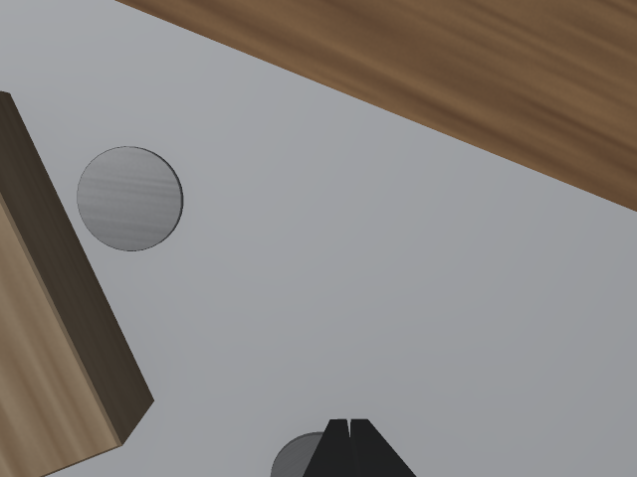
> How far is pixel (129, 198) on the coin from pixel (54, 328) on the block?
34 millimetres
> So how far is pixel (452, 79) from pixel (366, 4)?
25 millimetres
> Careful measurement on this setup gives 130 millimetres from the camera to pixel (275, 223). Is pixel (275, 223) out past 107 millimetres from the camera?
yes
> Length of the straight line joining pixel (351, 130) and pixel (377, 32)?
22 millimetres
